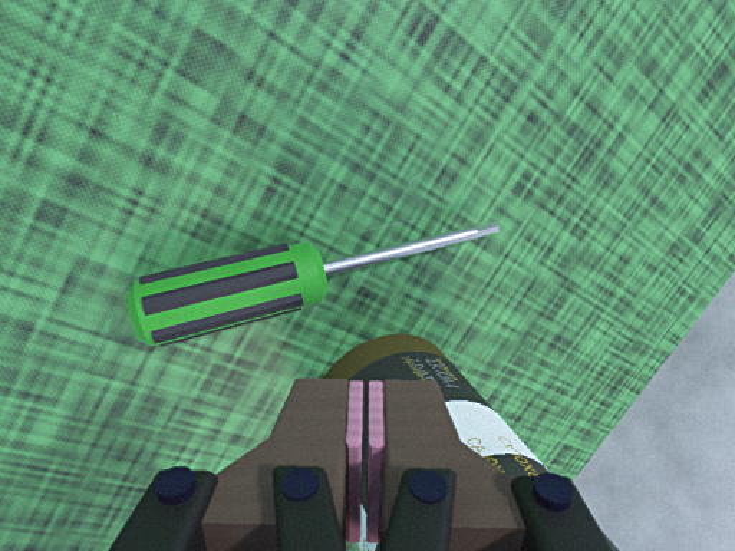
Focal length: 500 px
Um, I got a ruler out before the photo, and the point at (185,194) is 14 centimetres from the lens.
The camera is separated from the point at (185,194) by 14 centimetres.
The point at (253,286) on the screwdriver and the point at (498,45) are 10.4 centimetres apart.
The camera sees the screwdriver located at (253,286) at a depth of 13.7 centimetres.
